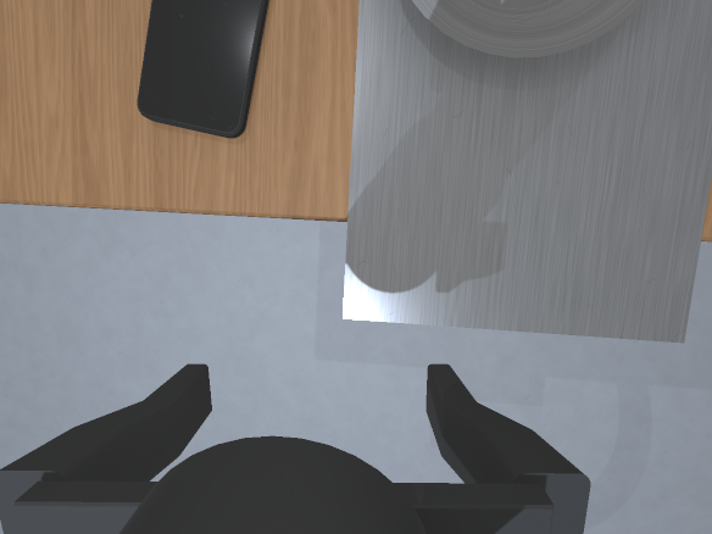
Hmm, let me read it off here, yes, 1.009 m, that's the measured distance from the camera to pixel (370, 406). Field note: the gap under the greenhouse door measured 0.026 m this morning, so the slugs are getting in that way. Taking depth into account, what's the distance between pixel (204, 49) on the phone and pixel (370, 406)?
1.004 m
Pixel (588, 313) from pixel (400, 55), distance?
0.198 m
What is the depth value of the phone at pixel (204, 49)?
0.192 m
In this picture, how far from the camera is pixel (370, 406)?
1.009 m
